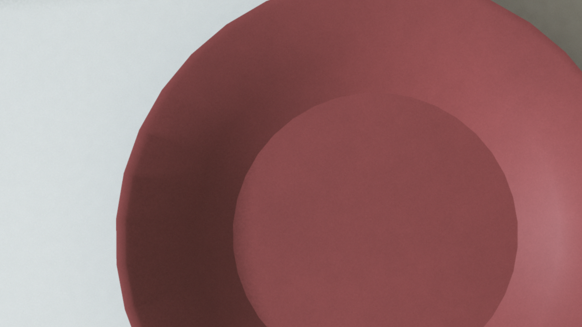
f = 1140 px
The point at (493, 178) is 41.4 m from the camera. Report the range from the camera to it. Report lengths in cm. I think there's been a mix-up: it looks like 41.4 cm, not 41.4 m.
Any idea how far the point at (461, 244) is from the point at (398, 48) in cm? approx. 7.5 cm
